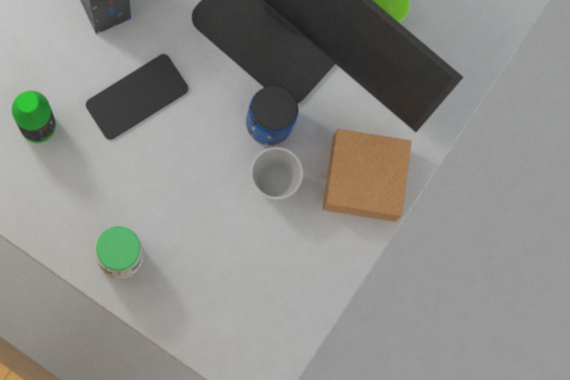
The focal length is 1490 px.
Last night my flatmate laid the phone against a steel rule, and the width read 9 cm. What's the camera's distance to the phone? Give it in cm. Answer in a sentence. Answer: It's 287 cm away.
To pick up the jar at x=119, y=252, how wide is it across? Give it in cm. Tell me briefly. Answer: 8 cm
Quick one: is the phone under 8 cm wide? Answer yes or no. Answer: No
